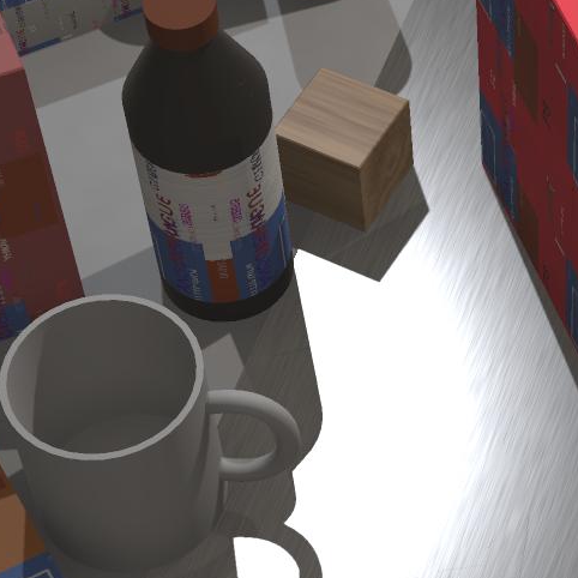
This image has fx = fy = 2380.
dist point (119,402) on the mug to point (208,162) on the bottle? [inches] 4.8 inches
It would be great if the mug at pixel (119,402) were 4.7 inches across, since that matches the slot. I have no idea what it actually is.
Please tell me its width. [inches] 4.6 inches
